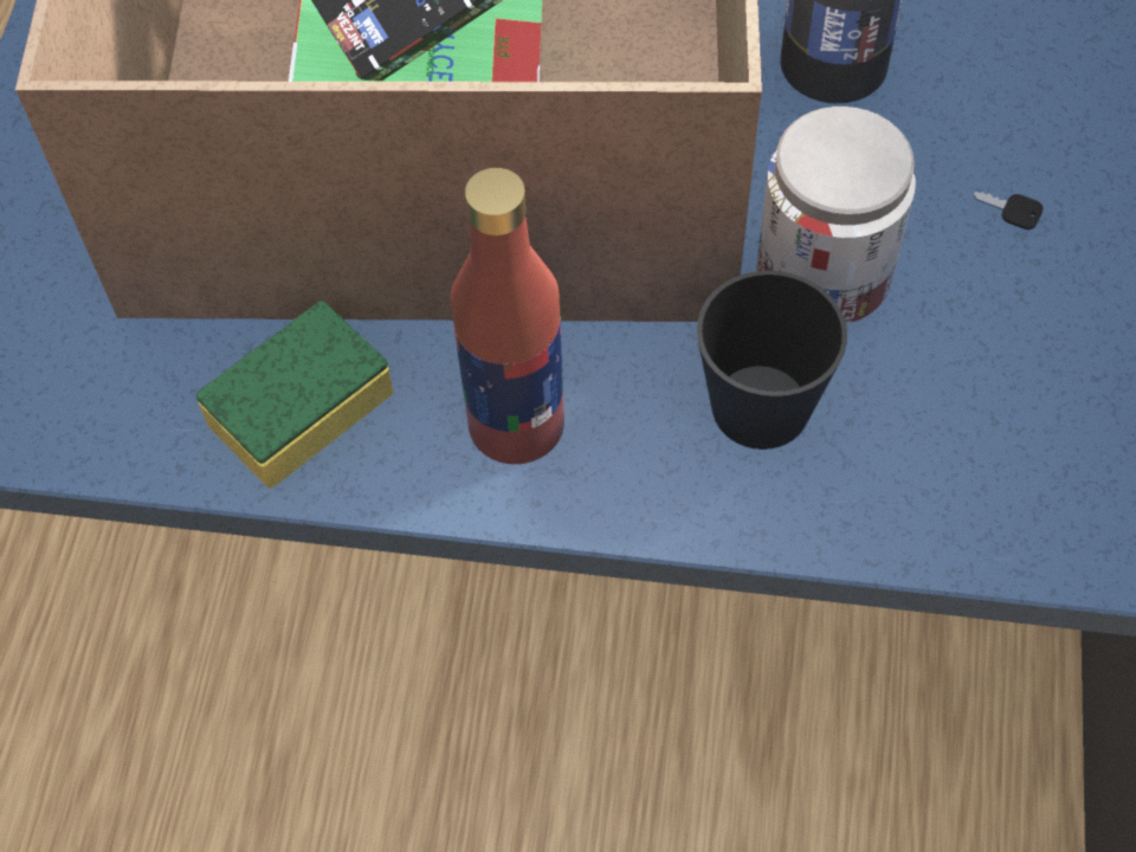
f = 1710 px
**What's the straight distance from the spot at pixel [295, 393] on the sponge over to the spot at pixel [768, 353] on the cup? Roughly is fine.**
29 cm

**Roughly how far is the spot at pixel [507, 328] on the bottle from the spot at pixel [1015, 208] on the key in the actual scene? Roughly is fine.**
40 cm

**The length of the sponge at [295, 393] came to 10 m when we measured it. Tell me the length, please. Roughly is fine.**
That 10 m doesn't fit this picture. I'd estimate 10 cm.

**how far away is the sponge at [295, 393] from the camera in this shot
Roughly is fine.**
103 cm

